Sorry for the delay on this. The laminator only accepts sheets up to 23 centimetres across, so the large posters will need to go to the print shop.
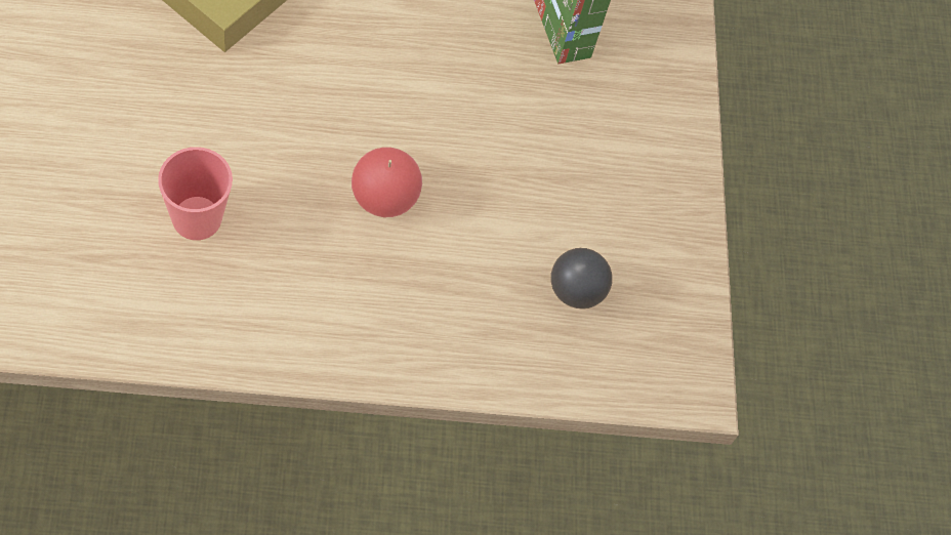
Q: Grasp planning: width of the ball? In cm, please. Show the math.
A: Distance from the camera ≈ 153.7 cm
Opposite edges: (559, 256), (602, 299)
Size in the image = √((602 − 559)² + (299 − 256)²) = 61 px
Focal length ≈ 1680 px
Actual size = distance from the camera × size in the image / focal length = 153.7 × 61 / 1680 = 5.6 cm
